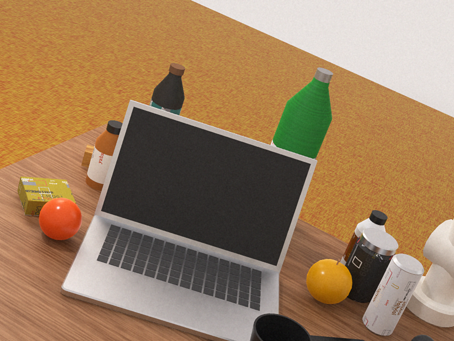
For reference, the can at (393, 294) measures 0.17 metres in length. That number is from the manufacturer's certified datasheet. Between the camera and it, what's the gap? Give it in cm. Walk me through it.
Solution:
Real size = 17.0 cm (as stated)
Endpoints: (374, 333), (412, 256)
Size in the image = √((412 - 374)² + (333 - 256)²) = 86 px
Focal length ≈ 760 px
Distance from the camera = focal length · real size / size in the image = 760 · 17.0 / 86 = 150.2 cm
